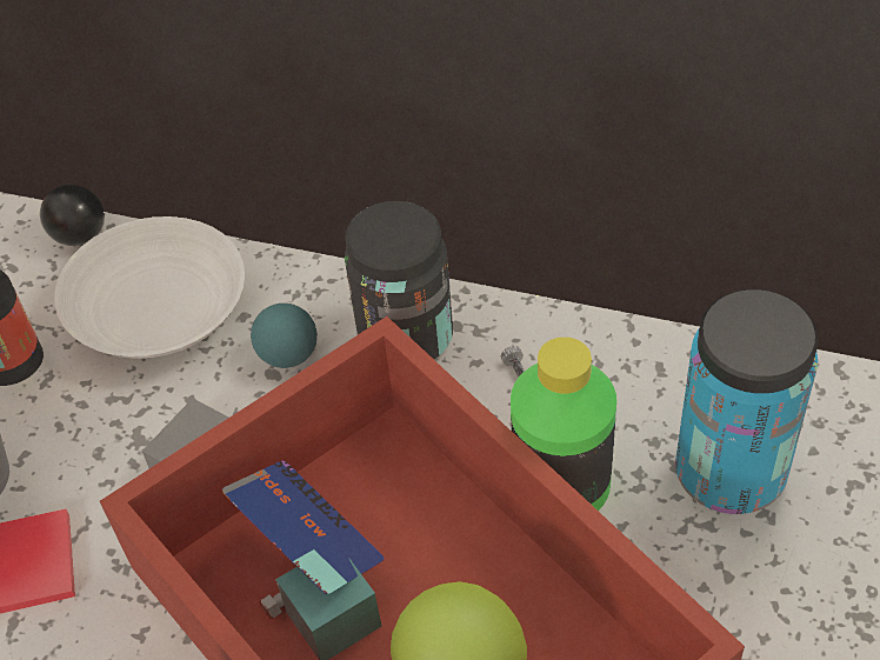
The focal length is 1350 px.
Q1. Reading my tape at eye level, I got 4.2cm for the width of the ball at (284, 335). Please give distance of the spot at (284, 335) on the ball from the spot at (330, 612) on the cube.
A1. 20.9cm

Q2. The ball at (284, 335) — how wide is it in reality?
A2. 4.2cm

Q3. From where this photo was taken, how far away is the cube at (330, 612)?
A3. 74.7cm

